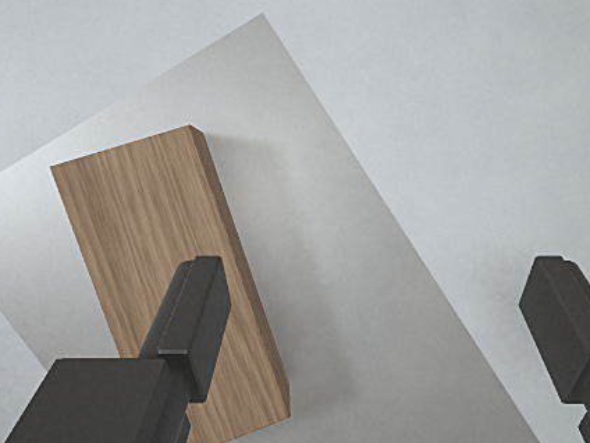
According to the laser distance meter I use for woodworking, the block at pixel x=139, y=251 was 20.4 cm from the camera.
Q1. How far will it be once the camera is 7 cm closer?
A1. 13.4 cm

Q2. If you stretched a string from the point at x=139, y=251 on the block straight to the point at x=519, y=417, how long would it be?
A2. Around 24.1 cm

